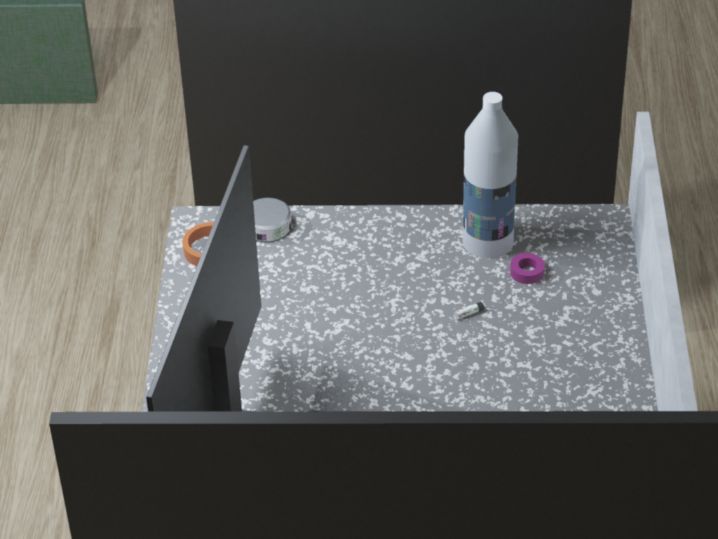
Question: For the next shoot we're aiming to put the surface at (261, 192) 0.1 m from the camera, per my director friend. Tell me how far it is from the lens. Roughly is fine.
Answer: The depth of the surface at (261, 192) is 3.7 m.

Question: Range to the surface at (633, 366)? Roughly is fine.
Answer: The surface at (633, 366) has a depth from the camera of 3 m.

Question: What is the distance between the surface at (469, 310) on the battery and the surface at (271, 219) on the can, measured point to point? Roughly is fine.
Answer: Measured in 3D, the distance from the surface at (469, 310) on the battery to the surface at (271, 219) on the can is 0.4 m.

